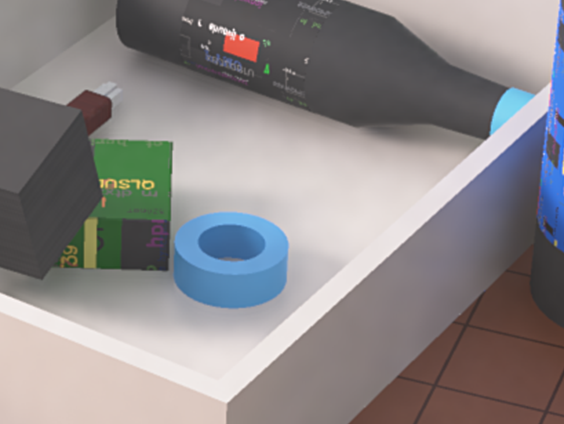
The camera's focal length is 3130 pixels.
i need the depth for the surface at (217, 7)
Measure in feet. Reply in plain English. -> The camera sees the surface at (217, 7) at a depth of 5.3 feet.
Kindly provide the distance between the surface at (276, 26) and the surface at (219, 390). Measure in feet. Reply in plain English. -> In the real scene, the surface at (276, 26) and the surface at (219, 390) are separated by 1.1 feet, point to point.
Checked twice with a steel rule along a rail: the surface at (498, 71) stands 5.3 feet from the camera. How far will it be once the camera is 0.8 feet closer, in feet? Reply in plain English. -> Going by the figure you gave, it's 4.5 feet.
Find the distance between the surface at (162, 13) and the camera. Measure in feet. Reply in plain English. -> The distance from the camera to the surface at (162, 13) is 5.3 feet.
